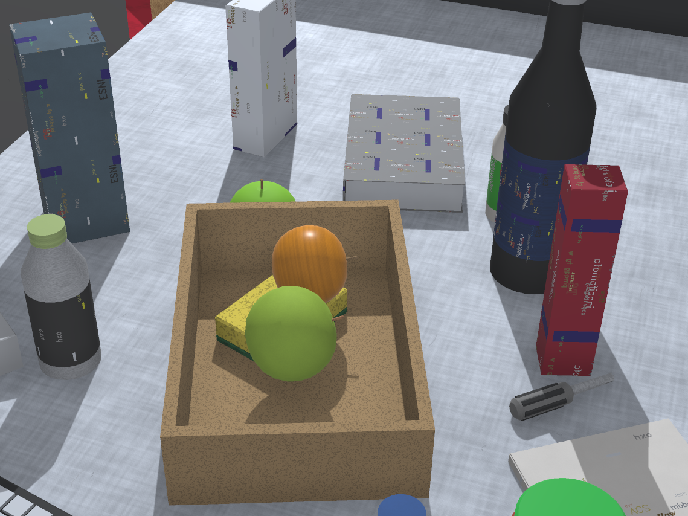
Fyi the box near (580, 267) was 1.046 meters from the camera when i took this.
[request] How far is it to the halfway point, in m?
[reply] 0.523 meters.
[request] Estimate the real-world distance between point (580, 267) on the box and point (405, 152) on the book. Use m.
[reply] Approx. 0.403 meters.
